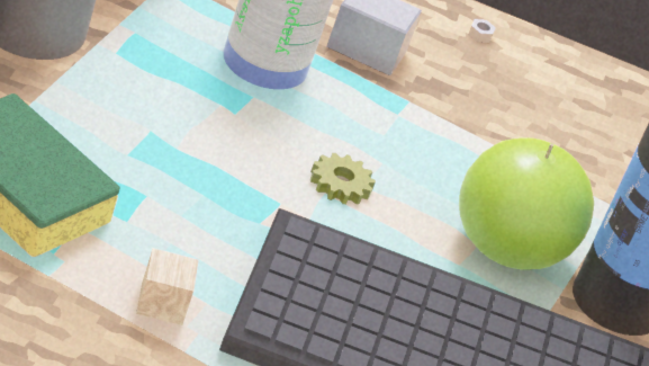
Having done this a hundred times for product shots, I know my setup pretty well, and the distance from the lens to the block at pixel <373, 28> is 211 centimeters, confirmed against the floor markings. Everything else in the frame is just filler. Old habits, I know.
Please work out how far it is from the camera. 211 centimeters
